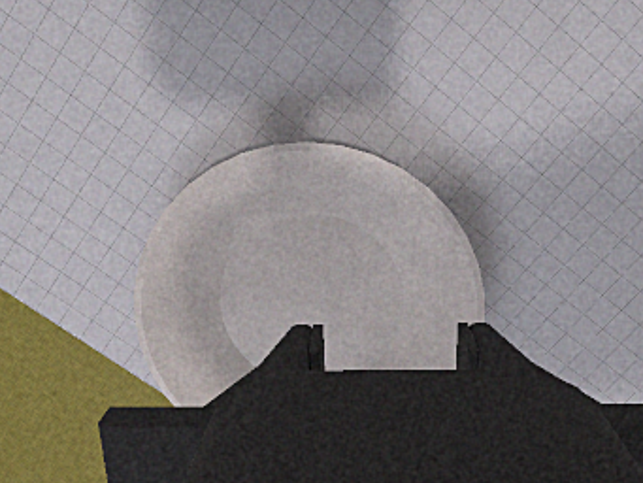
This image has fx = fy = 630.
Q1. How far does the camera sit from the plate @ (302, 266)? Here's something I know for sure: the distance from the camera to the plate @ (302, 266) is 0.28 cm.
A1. 0.28 cm can't be right. It looks like about 0.284 meters.

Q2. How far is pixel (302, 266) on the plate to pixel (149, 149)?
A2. About 0.083 meters.

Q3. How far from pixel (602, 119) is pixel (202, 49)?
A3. Around 0.169 meters, point to point.

